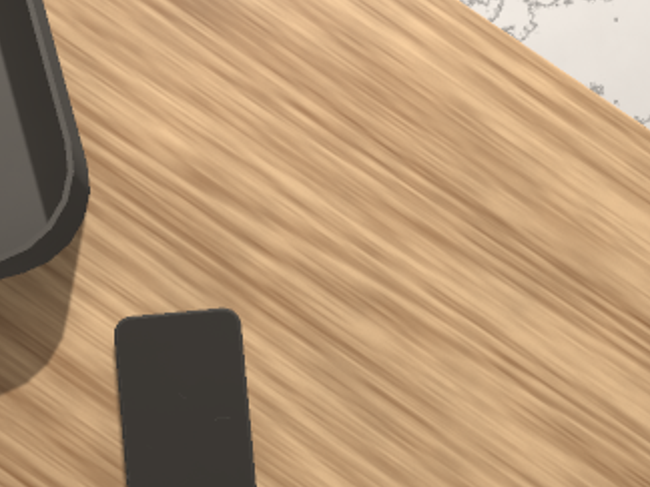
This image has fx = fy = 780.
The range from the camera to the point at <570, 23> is 48.3 inches.
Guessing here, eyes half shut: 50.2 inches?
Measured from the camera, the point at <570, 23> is 48.3 inches away.
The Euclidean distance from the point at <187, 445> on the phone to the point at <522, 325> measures 7.9 inches.
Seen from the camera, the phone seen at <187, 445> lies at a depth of 16.2 inches.
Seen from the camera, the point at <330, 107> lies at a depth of 18.1 inches.
